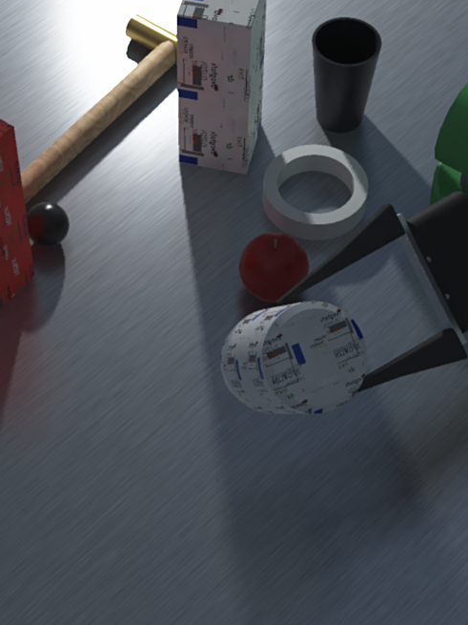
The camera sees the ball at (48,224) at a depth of 1.52 m.
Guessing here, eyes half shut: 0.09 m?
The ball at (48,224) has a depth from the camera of 1.52 m.
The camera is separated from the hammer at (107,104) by 1.63 m.
